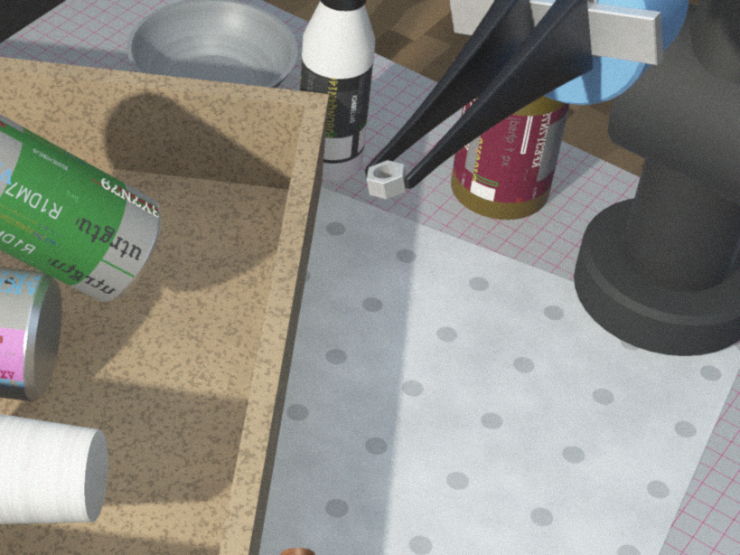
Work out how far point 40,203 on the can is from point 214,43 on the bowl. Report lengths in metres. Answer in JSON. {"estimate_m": 0.346}
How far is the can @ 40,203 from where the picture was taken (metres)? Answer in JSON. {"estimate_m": 0.81}
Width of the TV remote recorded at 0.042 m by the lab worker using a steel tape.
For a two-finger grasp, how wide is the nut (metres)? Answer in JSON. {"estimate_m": 0.013}
